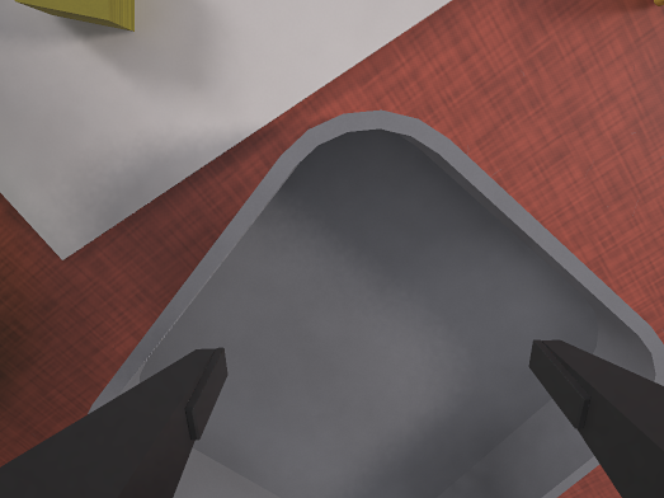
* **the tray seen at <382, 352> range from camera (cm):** 20.9
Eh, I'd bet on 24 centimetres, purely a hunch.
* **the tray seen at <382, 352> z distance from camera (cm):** 20.9
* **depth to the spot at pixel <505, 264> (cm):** 19.1
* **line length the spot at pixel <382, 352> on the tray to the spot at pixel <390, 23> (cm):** 15.8
